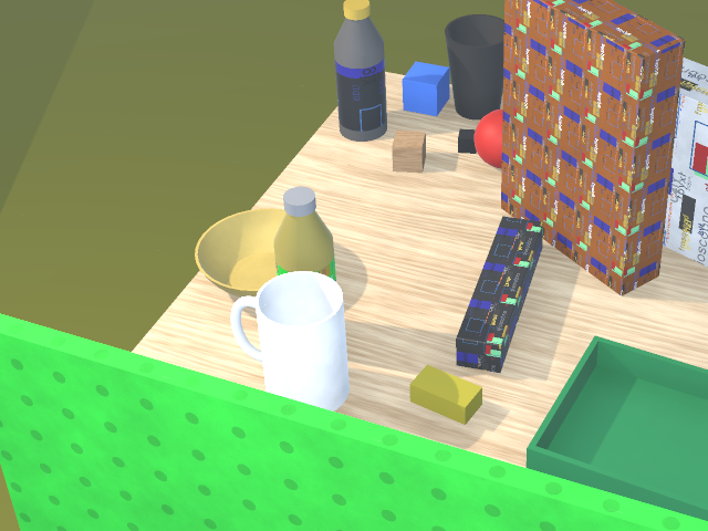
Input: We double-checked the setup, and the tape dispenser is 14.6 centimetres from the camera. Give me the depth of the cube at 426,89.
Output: Approximately 170.3 centimetres.
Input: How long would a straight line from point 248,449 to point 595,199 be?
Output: Approximately 50 centimetres.
